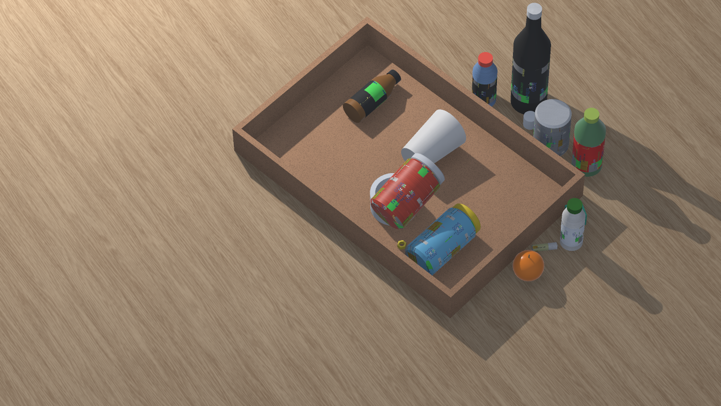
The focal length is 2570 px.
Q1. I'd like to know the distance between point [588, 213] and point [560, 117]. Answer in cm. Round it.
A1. 20 centimetres.

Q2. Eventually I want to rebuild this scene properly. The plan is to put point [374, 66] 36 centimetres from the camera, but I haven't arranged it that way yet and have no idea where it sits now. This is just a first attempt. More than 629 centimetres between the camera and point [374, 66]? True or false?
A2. False.

